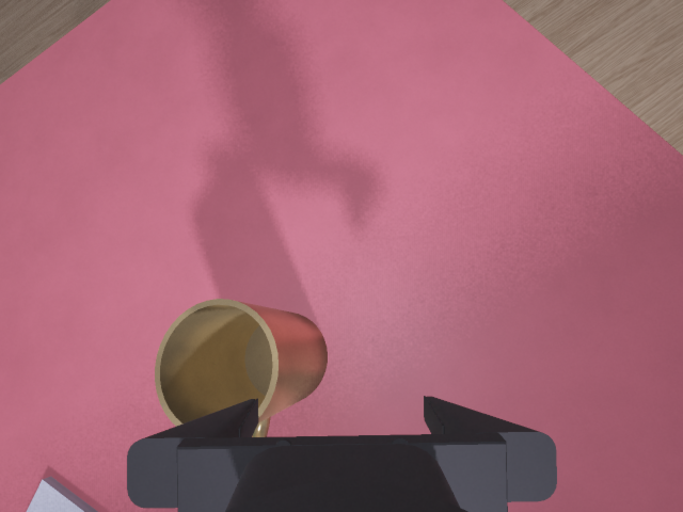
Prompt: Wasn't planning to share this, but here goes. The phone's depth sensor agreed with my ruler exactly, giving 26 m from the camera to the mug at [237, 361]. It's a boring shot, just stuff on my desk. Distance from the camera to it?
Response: Roughly 25.6 cm. The 26 m figure must have the wrong number or unit.

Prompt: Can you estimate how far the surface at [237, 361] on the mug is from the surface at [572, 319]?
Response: 22.8 cm

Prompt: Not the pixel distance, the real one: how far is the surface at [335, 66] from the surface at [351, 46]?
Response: 2.3 cm

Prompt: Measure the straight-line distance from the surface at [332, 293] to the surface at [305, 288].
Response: 2.2 cm

